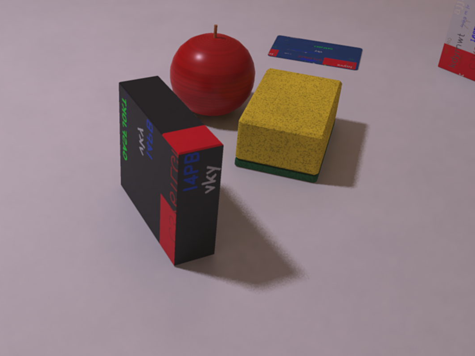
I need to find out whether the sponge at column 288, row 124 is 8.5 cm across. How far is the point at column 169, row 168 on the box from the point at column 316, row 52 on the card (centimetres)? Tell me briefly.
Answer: It comes to 33.8 cm.
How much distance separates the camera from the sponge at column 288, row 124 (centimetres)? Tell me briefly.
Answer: 44.2 cm or so.
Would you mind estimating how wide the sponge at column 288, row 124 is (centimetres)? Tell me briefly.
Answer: 6.2 cm or so.
